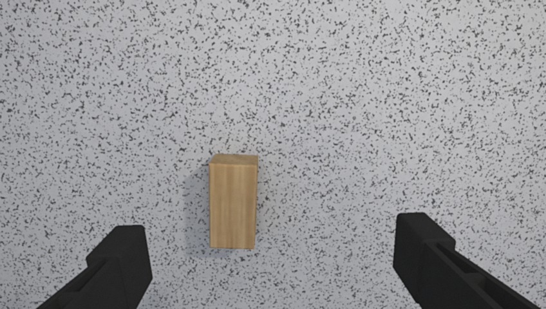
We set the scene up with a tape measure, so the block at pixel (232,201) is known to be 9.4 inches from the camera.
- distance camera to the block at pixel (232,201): 9.4 inches.
